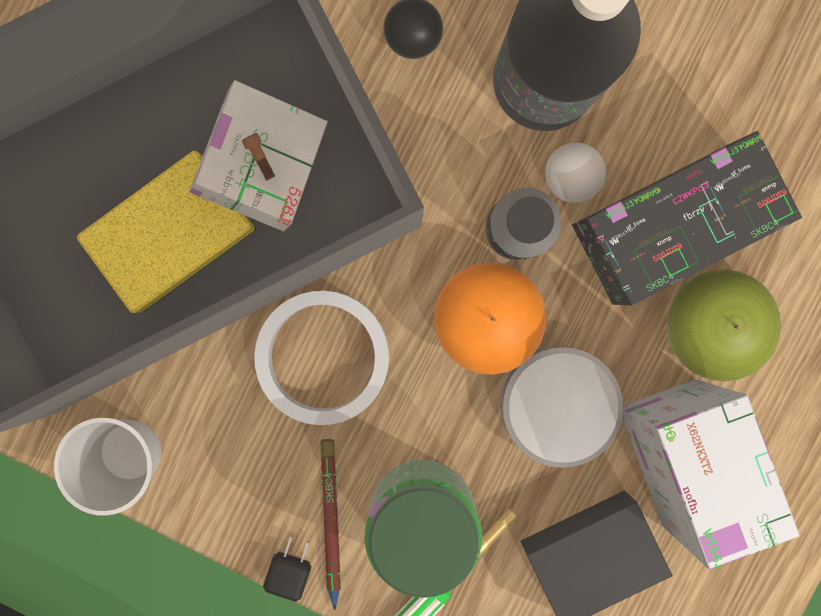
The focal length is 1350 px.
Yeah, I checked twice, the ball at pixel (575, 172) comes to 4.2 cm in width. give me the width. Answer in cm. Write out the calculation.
Actual size: about 4.2 cm (as stated)
So the width is 4.2 cm.
